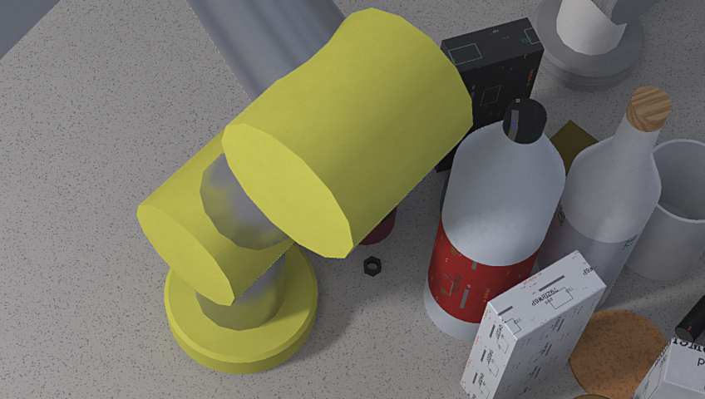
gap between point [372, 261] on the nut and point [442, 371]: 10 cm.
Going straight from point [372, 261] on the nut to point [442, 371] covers 10 cm.
